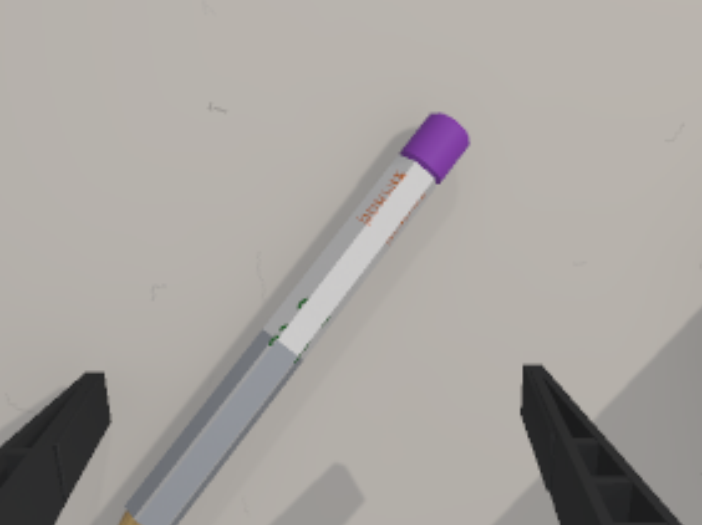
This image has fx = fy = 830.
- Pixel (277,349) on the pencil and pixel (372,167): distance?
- 4.3cm
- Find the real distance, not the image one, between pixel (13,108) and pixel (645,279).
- 14.1cm
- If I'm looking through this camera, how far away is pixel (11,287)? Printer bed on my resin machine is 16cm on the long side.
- 15.7cm
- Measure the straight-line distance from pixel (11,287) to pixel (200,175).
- 4.1cm
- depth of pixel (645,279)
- 19.3cm
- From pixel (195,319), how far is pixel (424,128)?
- 6cm
